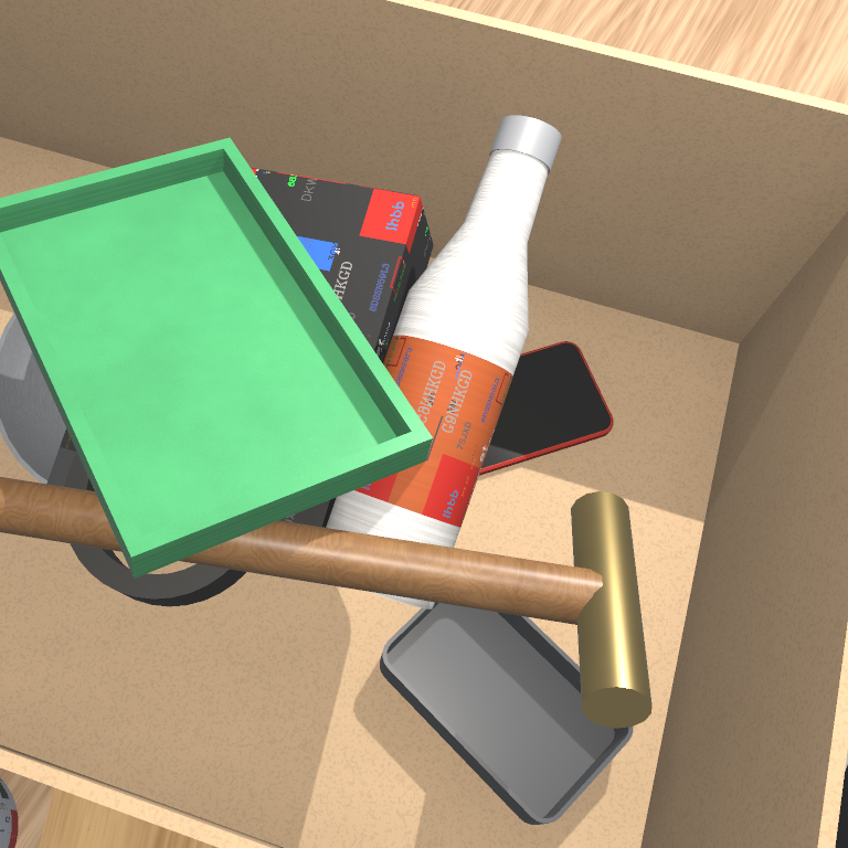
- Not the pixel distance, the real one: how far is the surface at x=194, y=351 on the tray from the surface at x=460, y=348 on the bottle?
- ~123 mm
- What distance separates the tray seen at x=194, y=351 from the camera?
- 476 mm or so.
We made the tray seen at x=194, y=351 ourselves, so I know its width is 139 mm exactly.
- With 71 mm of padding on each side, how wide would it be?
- That would be 281 mm.
